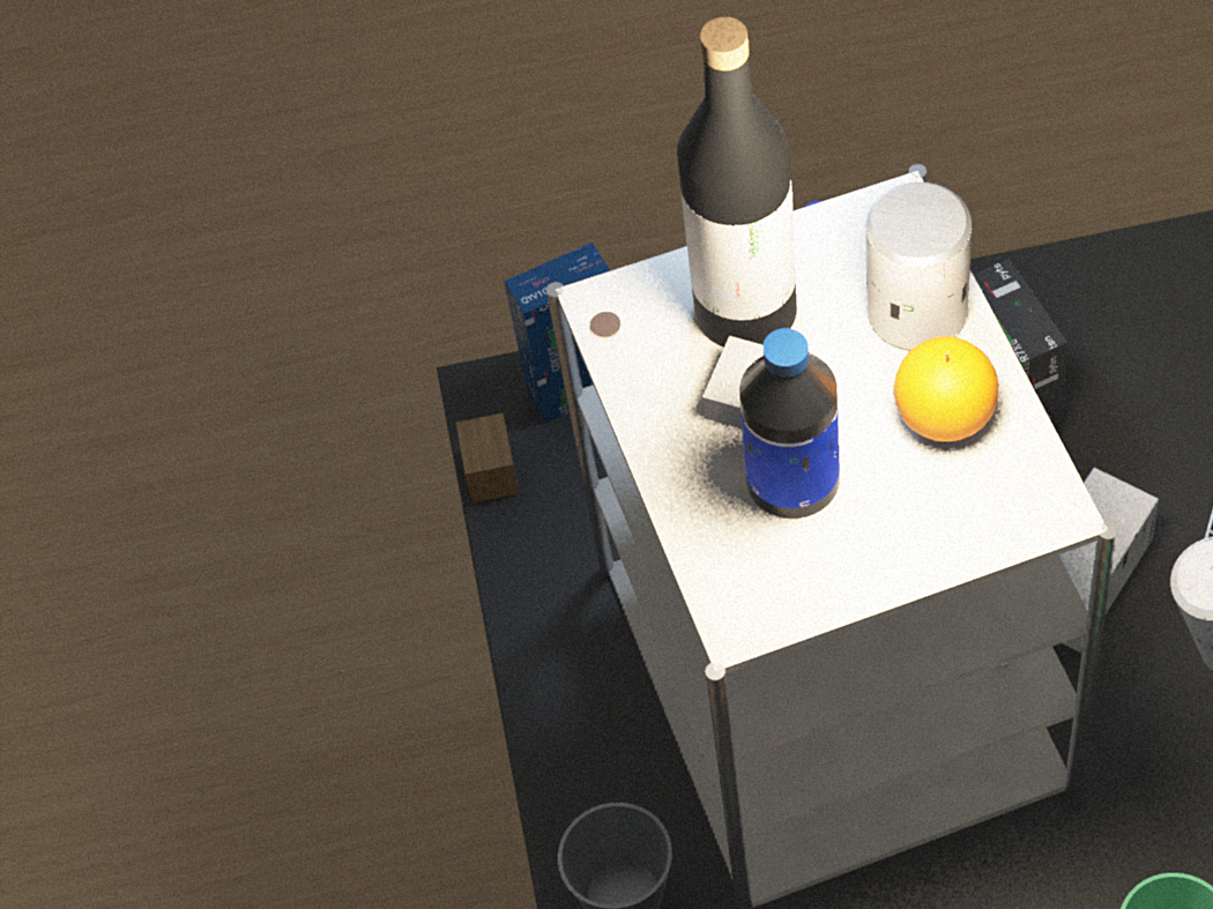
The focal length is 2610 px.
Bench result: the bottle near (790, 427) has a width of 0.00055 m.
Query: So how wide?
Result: It looks closer to 0.06 m, so I'd double-check that 0.00055 m.
